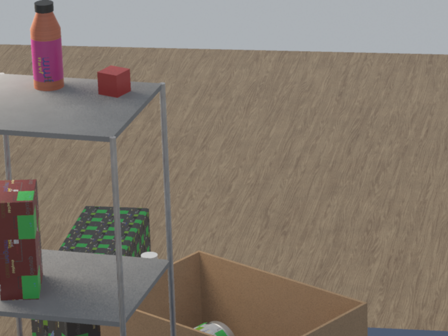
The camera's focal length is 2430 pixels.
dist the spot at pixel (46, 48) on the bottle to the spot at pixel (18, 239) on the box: 30 cm
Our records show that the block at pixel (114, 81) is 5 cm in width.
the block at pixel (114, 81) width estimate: 5 cm
